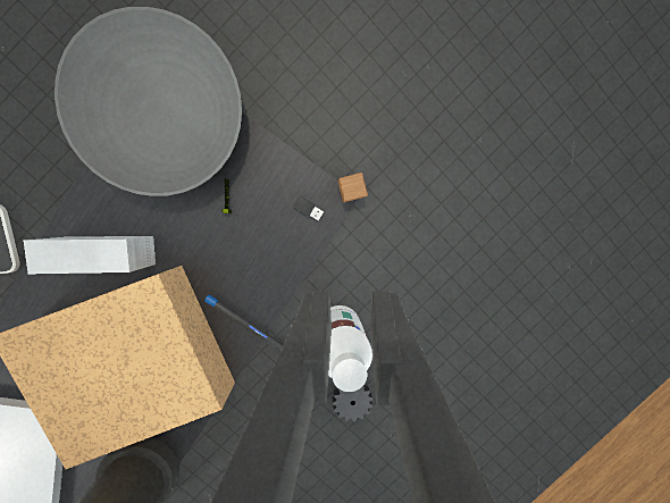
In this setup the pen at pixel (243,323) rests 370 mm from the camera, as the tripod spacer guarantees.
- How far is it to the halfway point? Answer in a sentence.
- That comes to 185 mm.
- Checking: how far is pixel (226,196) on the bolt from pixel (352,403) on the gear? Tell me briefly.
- Straight line: 297 mm.
